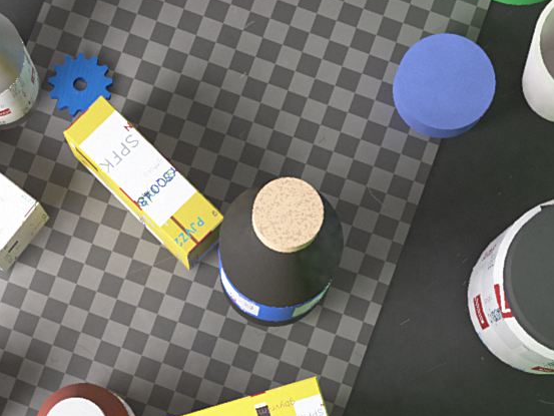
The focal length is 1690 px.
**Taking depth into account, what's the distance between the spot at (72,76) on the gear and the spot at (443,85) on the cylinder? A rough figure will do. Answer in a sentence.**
From the spot at (72,76) on the gear to the spot at (443,85) on the cylinder it is 0.21 m.

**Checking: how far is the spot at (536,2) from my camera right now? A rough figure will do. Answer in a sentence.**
The distance from the camera to the spot at (536,2) is 0.98 m.

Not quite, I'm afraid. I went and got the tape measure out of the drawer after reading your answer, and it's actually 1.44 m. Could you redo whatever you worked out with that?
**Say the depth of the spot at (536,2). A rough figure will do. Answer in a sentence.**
The range from the camera to the spot at (536,2) is 1.44 m.

